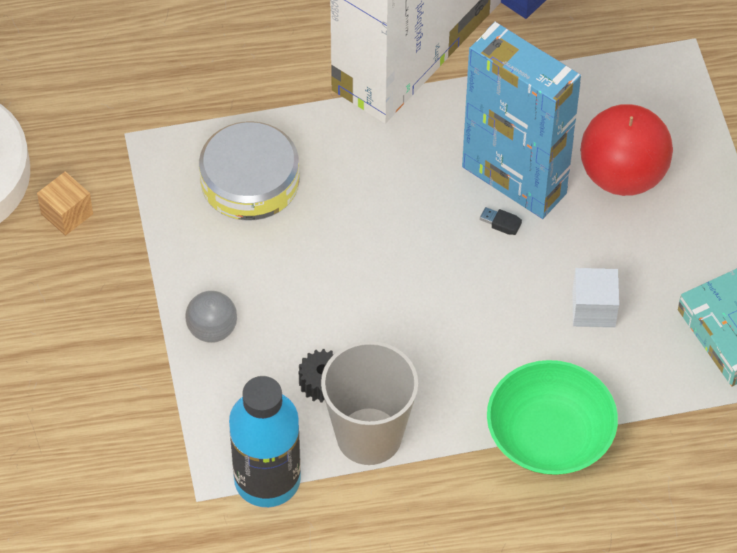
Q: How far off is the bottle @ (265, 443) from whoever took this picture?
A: 194 centimetres
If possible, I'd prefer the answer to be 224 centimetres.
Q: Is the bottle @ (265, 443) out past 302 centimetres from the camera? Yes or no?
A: no
